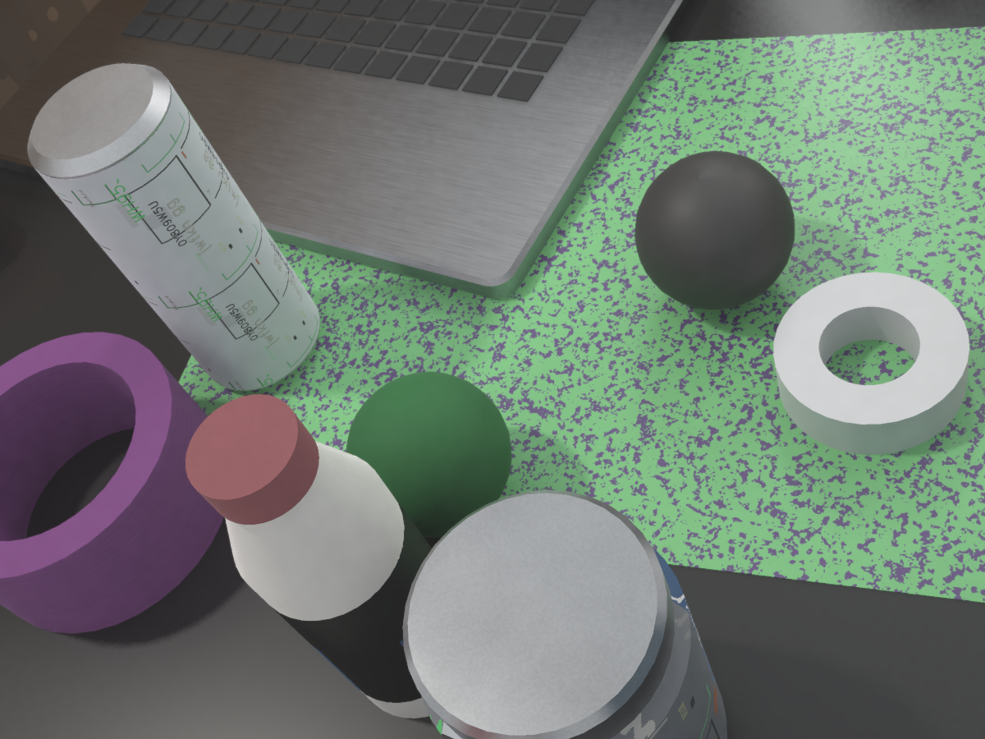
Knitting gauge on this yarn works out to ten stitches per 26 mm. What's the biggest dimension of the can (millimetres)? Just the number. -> 137
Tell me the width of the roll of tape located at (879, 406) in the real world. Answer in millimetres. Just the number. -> 60
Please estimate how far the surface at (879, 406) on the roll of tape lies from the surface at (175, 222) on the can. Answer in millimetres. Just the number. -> 242
